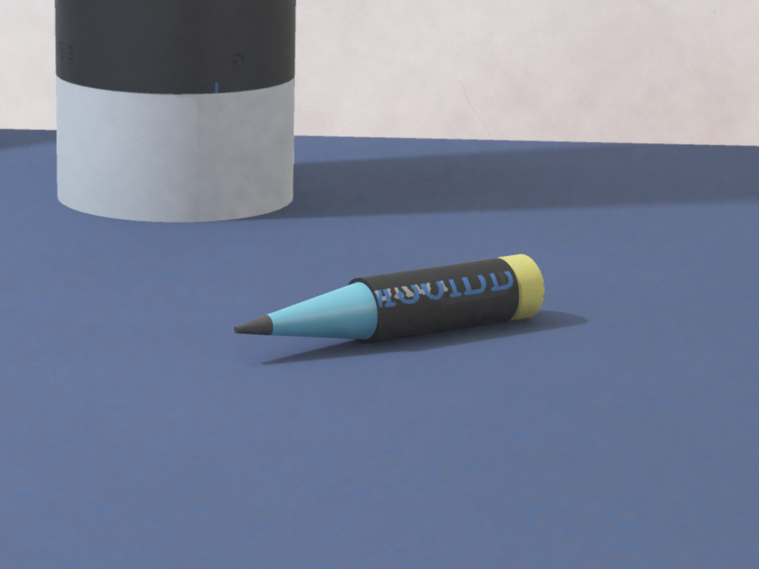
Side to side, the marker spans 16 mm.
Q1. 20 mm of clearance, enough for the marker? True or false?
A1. true

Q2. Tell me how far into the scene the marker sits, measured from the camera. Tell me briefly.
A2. The depth is 596 mm.

